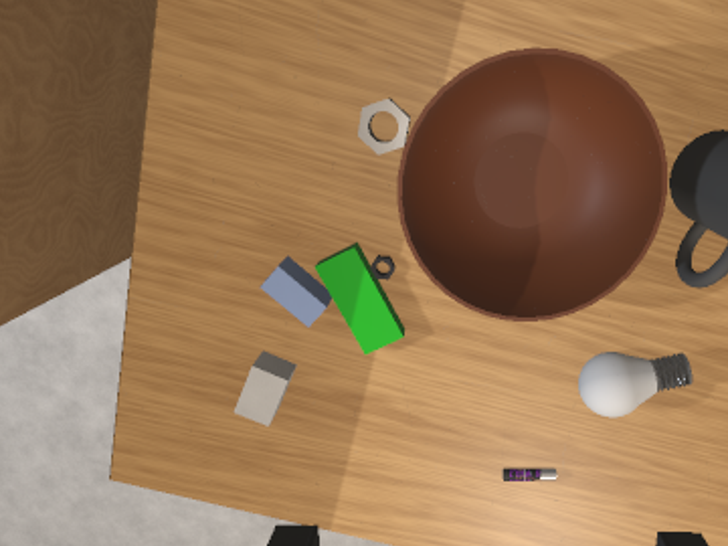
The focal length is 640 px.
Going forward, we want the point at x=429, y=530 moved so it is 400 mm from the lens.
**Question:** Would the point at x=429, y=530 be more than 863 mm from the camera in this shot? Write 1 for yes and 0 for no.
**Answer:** 0

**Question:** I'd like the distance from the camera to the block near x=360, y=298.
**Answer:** approx. 476 mm

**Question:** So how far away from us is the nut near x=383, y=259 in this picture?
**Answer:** approx. 476 mm

